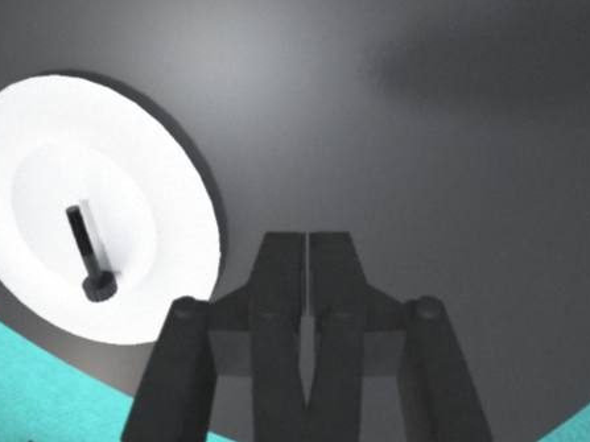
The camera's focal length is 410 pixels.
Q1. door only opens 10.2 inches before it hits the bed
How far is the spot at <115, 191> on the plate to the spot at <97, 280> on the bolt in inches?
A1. About 2.9 inches.

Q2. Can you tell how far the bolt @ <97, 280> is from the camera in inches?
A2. 11.5 inches from the camera.

